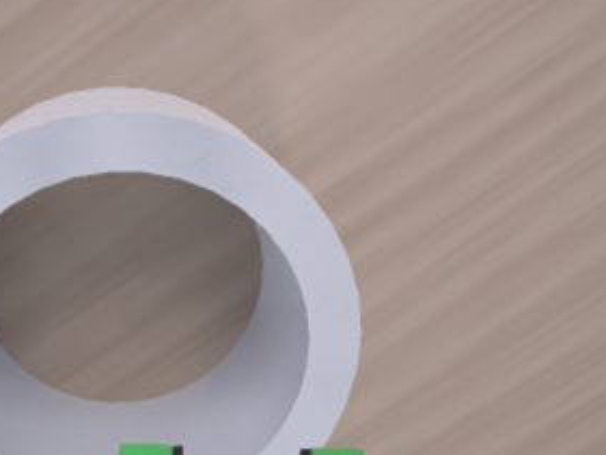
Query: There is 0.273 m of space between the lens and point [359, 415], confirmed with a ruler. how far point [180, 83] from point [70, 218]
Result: 0.056 m
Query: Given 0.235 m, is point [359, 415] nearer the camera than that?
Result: No
